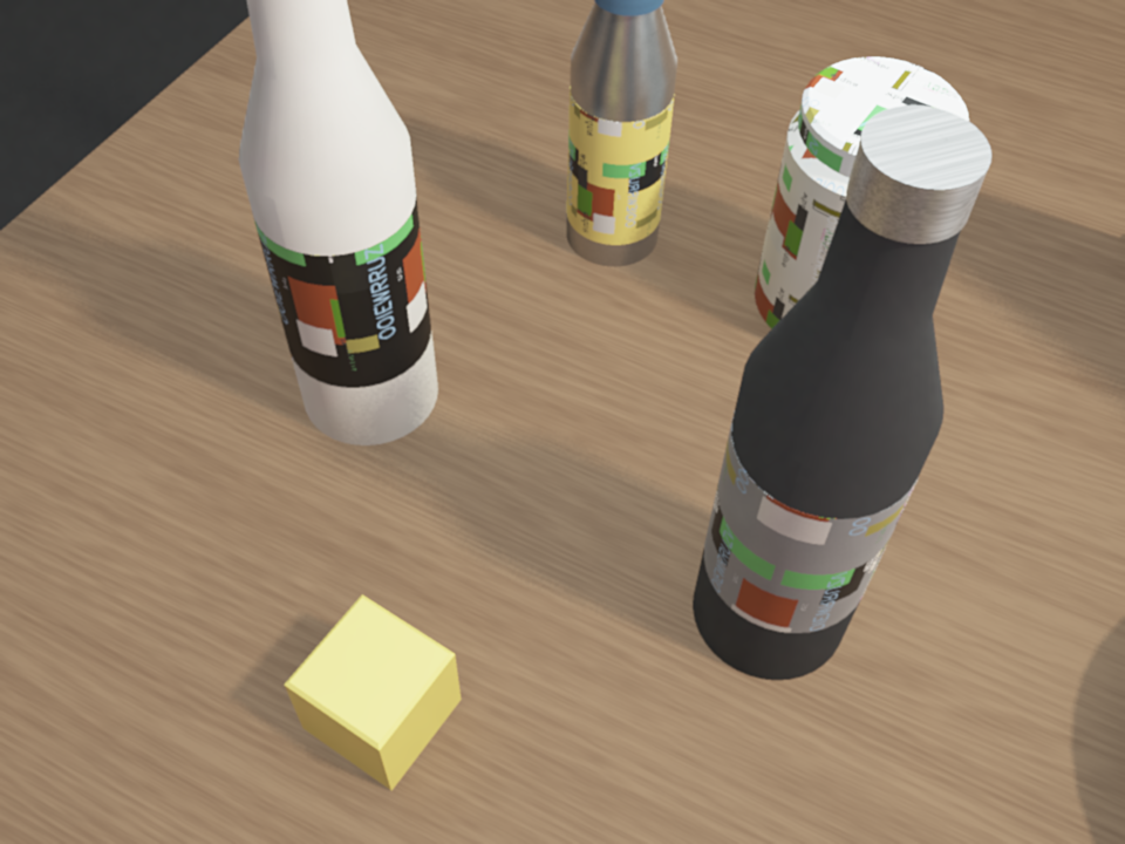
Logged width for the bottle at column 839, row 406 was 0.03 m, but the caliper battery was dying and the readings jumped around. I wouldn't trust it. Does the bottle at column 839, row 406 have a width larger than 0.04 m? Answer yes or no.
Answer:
Yes
